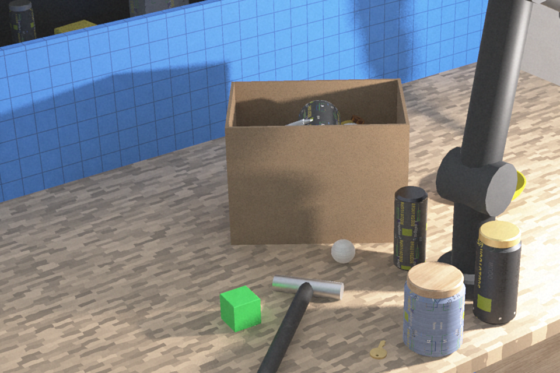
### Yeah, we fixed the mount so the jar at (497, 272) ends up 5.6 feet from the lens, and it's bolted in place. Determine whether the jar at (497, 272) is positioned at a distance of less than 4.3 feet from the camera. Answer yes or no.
No.

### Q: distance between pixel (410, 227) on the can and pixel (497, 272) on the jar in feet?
About 0.6 feet.

